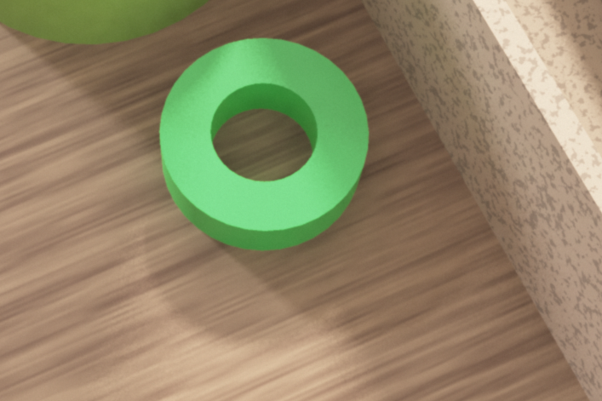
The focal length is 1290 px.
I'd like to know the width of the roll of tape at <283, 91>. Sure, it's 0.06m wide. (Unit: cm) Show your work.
Real size: about 6.0 cm (from the question)
There's nothing to calculate: the width is 6.0 cm.
